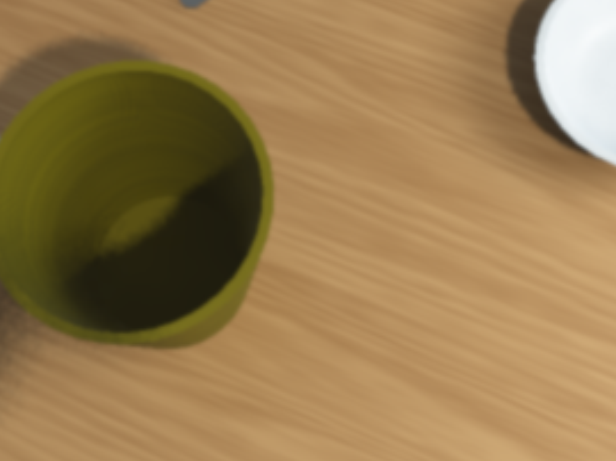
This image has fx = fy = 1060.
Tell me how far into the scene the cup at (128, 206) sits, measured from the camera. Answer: 36.9 centimeters
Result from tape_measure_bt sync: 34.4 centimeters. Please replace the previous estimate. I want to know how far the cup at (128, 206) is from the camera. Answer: 34.4 centimeters
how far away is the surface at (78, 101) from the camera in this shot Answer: 28.2 centimeters
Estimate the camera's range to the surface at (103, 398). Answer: 33.4 centimeters
